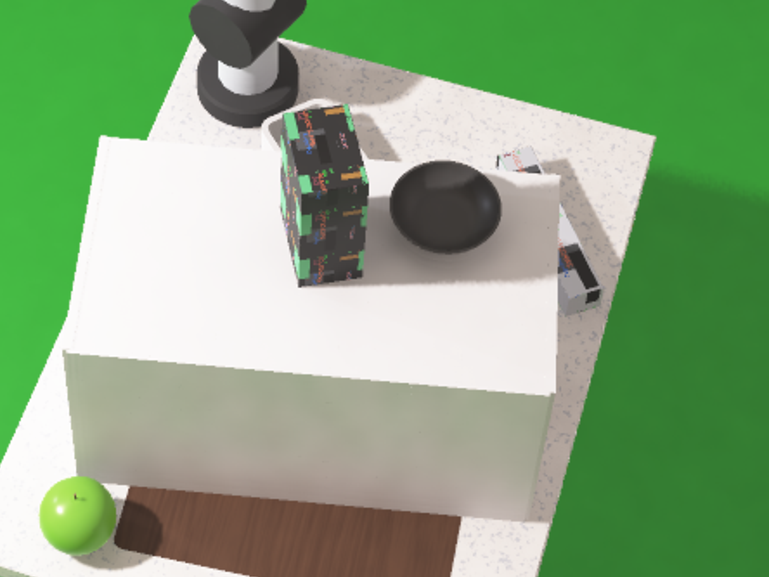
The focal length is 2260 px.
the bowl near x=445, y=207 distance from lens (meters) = 2.32
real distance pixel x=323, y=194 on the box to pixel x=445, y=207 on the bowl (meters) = 0.22
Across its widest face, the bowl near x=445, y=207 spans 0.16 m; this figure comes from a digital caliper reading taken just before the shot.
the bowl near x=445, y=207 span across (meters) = 0.16
